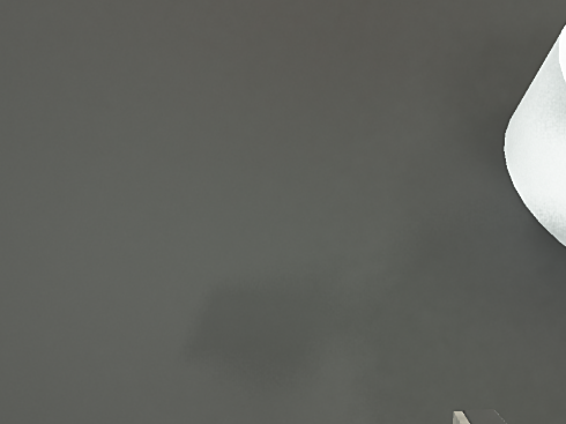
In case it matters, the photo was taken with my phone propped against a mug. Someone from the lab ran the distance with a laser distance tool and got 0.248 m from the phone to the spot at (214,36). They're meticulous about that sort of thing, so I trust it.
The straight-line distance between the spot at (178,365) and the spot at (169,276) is 0.028 m.
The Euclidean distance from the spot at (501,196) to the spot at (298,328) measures 0.091 m.
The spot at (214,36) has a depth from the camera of 0.248 m.
